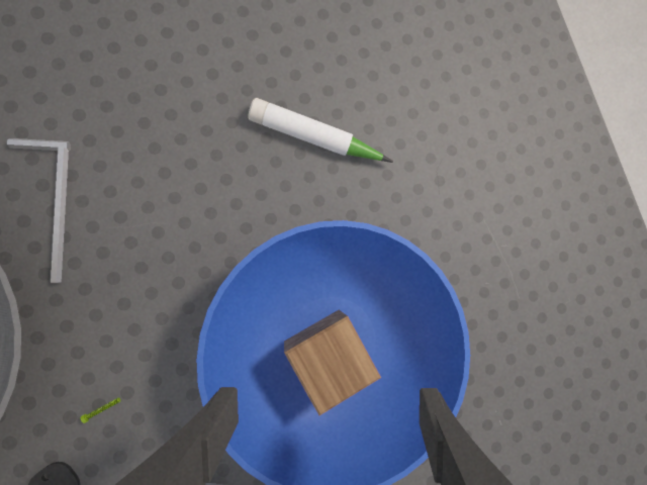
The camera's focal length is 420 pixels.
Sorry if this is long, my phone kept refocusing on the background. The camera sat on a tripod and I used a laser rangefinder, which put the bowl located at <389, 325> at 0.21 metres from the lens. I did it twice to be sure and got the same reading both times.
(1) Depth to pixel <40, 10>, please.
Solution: Approximately 0.207 metres.
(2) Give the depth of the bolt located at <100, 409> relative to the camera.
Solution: Approximately 0.196 metres.
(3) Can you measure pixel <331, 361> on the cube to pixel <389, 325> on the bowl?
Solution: Approximately 0.045 metres.
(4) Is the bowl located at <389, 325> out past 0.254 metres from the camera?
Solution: No.
